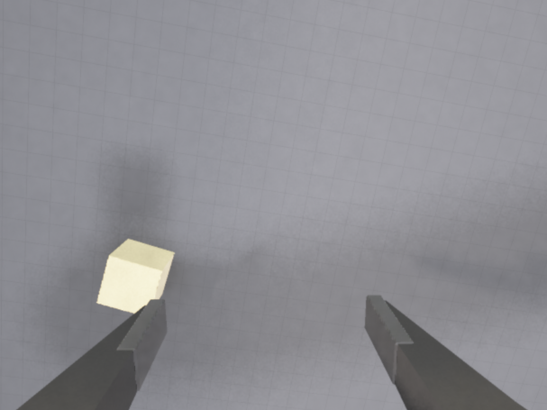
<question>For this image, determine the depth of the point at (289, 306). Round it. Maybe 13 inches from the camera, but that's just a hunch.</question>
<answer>approximately 10 inches</answer>
